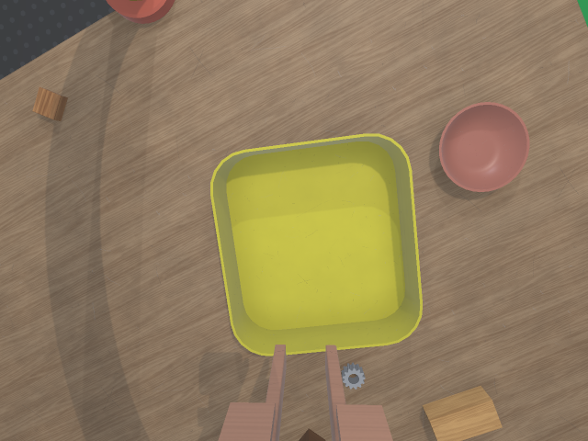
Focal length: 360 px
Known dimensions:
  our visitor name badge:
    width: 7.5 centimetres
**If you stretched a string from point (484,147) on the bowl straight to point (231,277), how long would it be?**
35.7 centimetres.

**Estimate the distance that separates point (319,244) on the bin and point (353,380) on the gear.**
19.8 centimetres.

